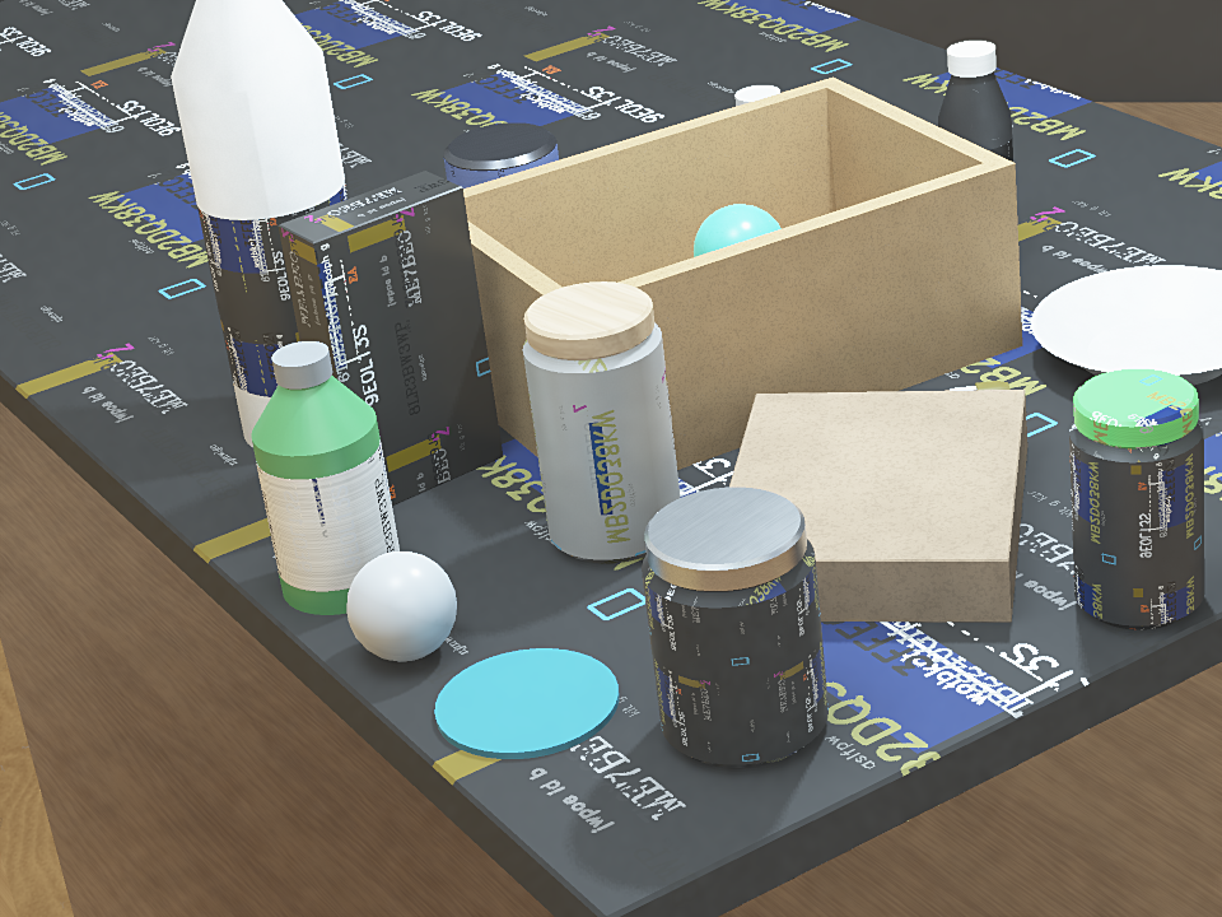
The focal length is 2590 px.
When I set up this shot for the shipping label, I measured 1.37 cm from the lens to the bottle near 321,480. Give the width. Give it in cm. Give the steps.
1.37 cm can't be right, so I'll go by the picture.
Distance from the camera ≈ 137.4 cm
Edges: (262, 488), (384, 466)
Size in the image = √((384 − 262)² + (488 − 466)²) = 124 px
True size = distance from the camera × size in the image ÷ focal length = 137.4 × 124 ÷ 2590 = 6.6 cm
